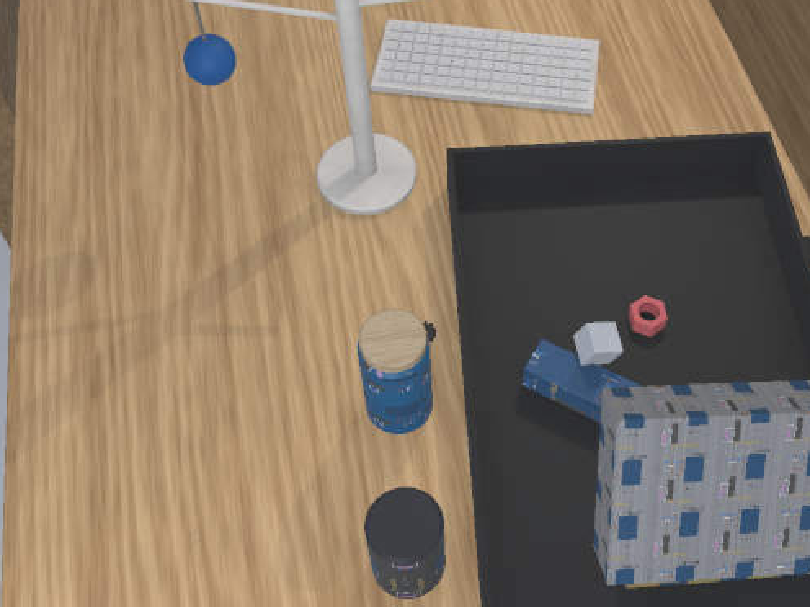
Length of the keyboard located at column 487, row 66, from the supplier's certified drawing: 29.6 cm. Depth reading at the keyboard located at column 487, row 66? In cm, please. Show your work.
Real span ≈ 29.6 cm (given)
Opposite edges: (379, 54), (595, 77)
Span in pixels = √((595 - 379)² + (77 - 54)²) = 217 px
Focal length ≈ 1100 px
Depth = focal length · real span / span in pixels = 1100 · 29.6 / 217 = 150.0 cm
